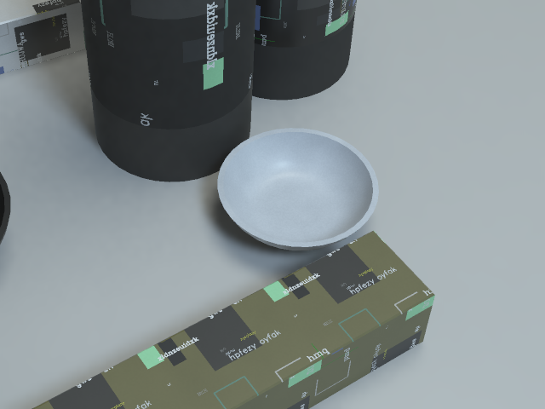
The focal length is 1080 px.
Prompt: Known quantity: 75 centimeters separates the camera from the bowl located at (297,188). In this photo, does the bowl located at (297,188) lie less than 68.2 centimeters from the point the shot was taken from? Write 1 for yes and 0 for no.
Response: 0

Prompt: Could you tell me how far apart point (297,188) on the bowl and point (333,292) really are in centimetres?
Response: 13.3 centimeters

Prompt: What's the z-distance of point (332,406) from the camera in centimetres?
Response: 64.2 centimeters

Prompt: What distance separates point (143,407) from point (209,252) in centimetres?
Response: 16 centimeters

